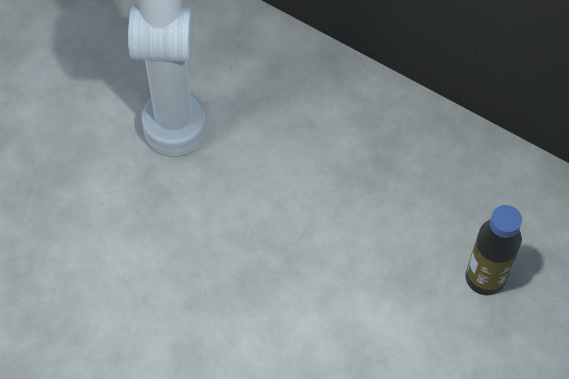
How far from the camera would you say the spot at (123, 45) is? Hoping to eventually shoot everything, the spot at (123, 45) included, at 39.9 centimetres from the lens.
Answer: Approximately 144.8 centimetres.
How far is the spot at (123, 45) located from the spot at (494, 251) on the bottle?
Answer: Just about 52.7 centimetres.
